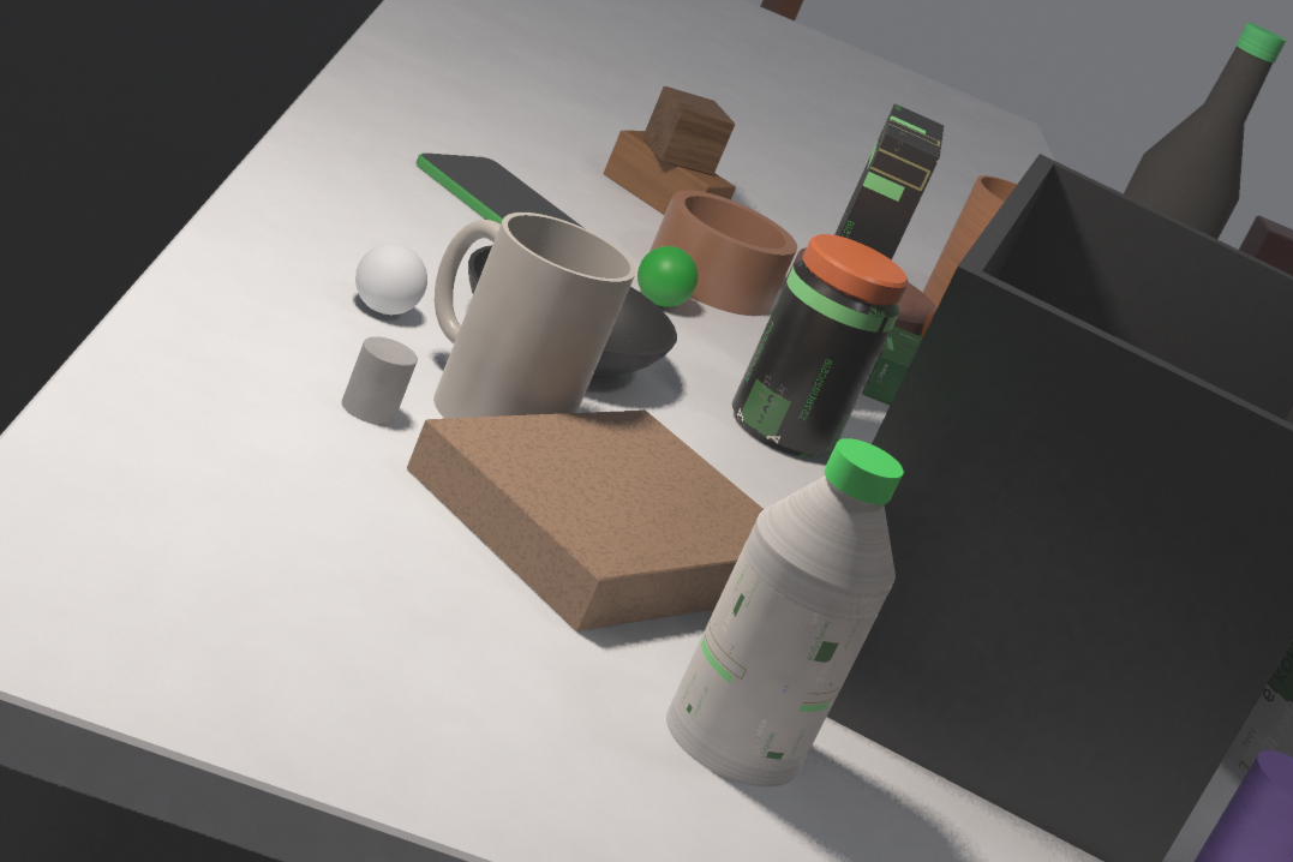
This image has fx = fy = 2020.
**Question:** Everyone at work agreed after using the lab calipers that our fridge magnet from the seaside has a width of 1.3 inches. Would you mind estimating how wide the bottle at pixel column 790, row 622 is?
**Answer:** About 2.4 inches

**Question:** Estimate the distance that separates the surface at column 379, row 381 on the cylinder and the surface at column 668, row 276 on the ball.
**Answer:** About 13.3 inches

